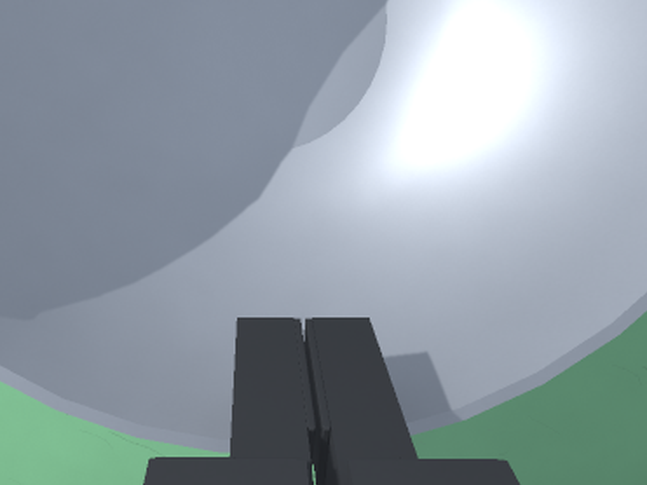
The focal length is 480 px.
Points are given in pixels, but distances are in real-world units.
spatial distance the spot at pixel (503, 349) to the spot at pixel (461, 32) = 95 millimetres
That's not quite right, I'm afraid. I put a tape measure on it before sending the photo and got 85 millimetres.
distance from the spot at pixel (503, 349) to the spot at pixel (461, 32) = 85 millimetres
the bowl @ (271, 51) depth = 135 millimetres
